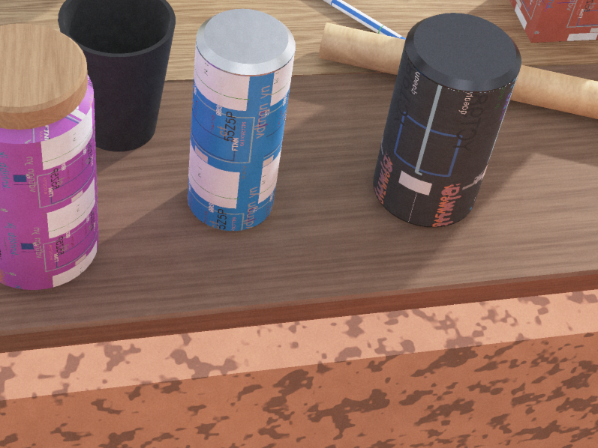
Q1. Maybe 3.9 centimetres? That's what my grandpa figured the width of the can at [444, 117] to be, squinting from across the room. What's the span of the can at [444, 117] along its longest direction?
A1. Approx. 13.2 centimetres.

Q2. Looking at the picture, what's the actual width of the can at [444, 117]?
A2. Approx. 6.4 centimetres.

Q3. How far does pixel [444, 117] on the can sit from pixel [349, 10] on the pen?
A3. Approx. 22.2 centimetres.

